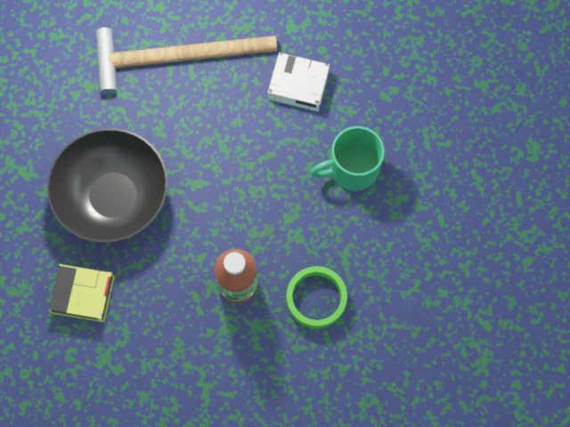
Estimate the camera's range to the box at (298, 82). That's 163 cm.
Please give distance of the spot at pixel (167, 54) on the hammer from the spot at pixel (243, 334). About 48 cm apart.
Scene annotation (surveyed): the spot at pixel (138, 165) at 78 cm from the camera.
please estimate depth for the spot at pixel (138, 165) 78 cm, as you mentioned.
